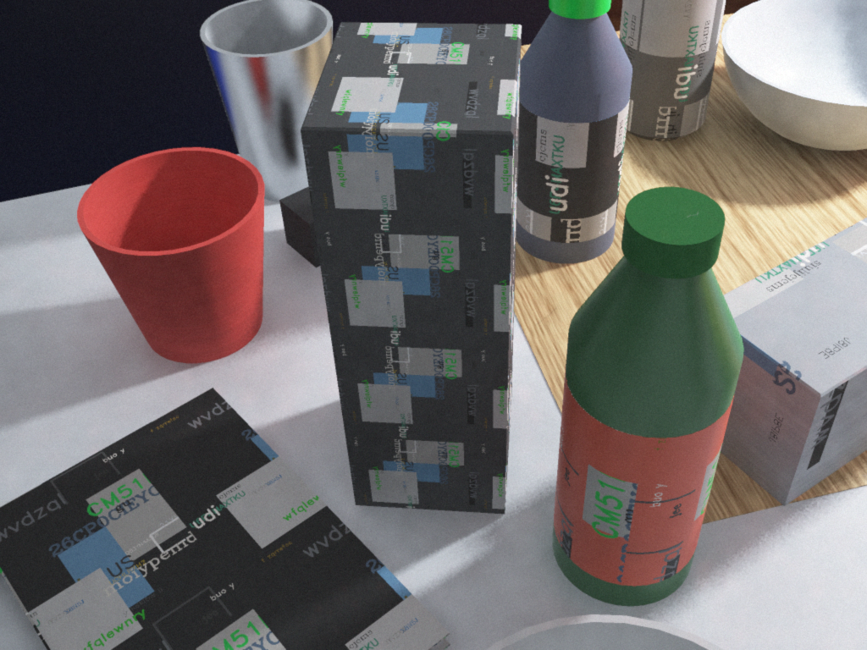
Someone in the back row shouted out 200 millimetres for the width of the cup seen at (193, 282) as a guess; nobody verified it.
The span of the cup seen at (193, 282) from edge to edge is 78 millimetres.
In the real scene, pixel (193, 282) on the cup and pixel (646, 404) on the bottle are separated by 237 millimetres, point to point.
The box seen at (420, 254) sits 337 millimetres from the camera.
